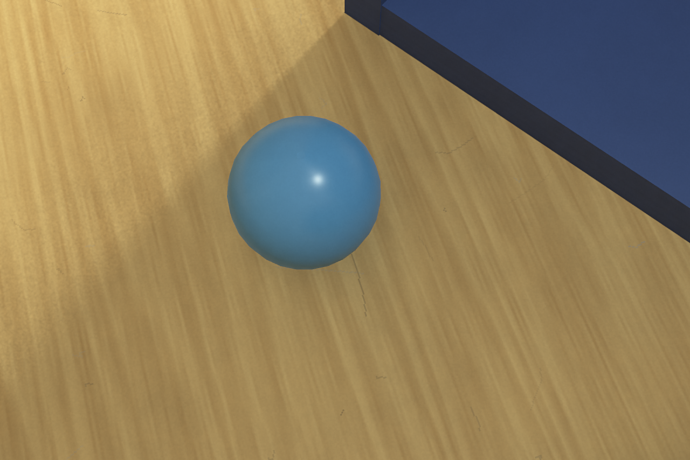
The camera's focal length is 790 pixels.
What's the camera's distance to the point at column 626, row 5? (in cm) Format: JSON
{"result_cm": 26}
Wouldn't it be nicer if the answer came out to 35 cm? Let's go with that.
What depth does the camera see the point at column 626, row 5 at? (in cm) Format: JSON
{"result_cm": 26}
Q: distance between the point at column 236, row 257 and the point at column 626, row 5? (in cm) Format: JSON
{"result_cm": 15}
